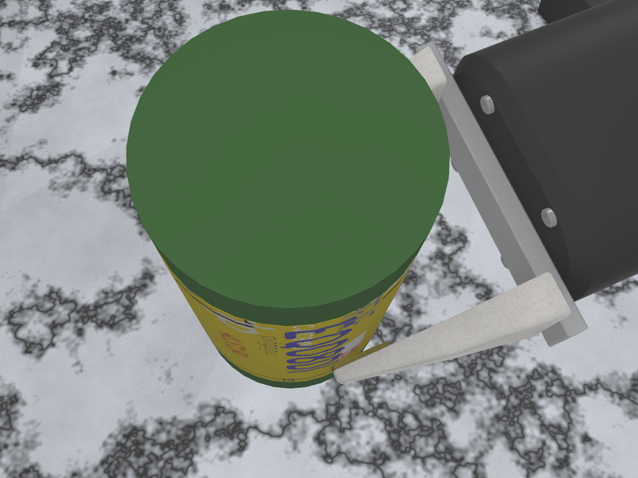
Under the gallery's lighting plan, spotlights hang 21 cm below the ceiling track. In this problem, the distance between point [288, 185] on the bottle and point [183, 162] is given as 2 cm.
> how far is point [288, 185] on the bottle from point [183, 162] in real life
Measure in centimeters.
From what you told me, 2 cm.
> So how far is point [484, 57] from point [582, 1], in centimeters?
I get 37 cm.
